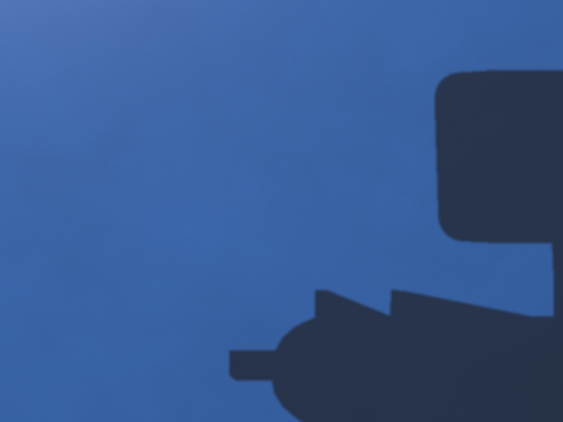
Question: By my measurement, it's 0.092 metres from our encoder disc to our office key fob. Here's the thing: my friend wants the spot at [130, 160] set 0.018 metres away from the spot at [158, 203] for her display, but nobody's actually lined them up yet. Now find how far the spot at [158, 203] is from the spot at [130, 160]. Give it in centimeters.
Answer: 1.7

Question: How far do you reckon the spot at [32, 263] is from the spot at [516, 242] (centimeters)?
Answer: 15.9

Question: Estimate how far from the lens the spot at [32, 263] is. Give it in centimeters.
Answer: 24.2

